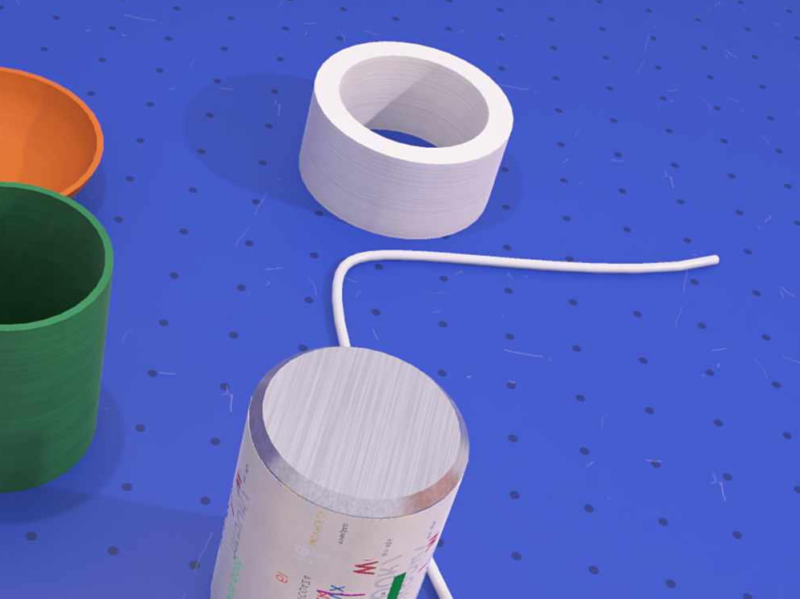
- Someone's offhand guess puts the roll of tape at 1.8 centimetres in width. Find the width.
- 9.6 centimetres
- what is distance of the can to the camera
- 46.1 centimetres
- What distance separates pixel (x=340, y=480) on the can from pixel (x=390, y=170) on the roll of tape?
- 26.4 centimetres
